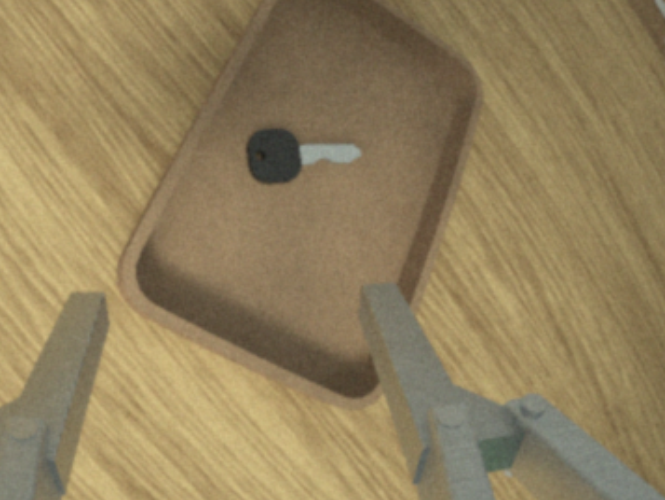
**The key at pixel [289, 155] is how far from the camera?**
22 cm or so.

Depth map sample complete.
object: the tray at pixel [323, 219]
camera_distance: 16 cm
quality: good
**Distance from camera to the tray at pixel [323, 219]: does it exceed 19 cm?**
no

